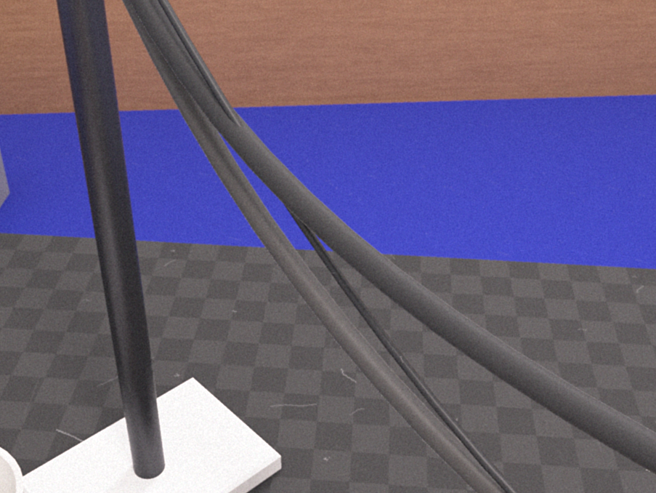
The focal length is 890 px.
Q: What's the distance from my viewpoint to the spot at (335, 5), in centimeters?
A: 275.9 centimeters
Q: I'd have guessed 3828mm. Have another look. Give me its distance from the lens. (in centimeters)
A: 275.9 centimeters
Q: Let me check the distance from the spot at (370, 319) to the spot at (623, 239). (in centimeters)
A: 220.8 centimeters
